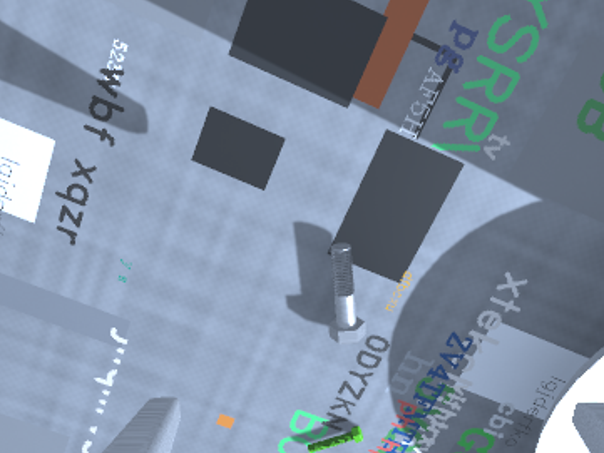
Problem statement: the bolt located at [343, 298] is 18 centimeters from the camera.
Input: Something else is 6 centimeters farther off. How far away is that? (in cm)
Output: 24 centimeters.
